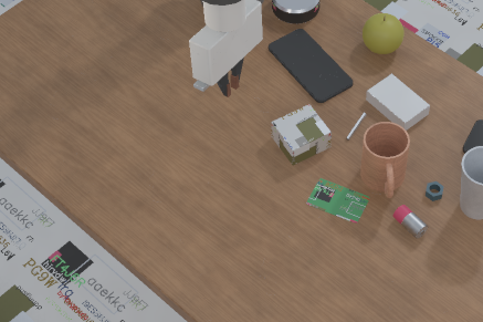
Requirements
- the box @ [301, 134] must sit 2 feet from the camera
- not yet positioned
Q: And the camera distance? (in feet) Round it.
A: 6
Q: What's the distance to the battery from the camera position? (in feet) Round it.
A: 5
